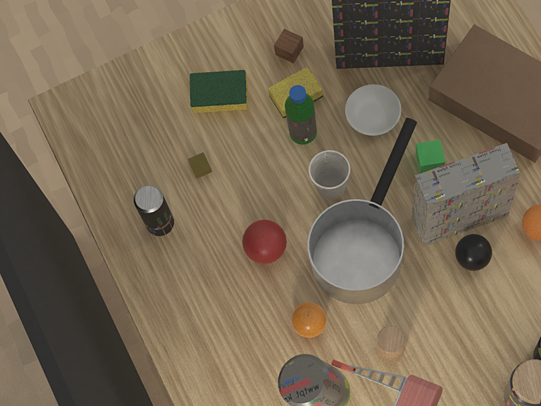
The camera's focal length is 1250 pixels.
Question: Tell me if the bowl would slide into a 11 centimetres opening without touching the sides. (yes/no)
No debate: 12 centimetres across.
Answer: no

